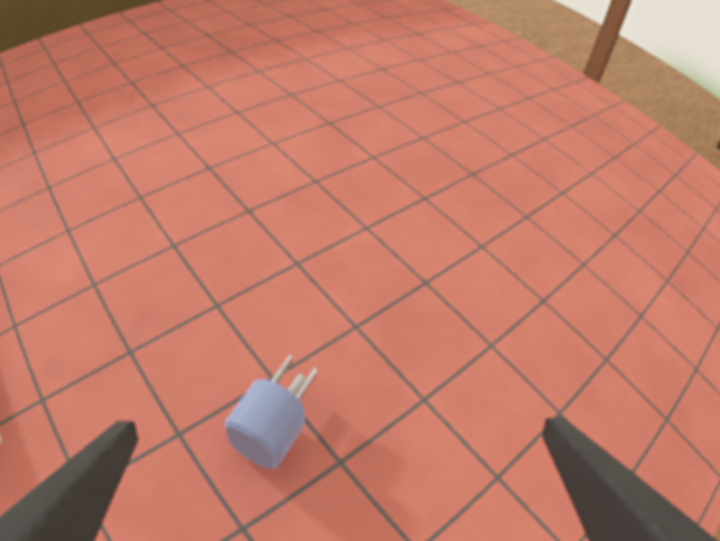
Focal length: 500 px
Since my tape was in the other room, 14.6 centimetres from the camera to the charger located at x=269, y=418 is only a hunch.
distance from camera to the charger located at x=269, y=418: 18.7 centimetres
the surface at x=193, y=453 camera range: 20.6 centimetres
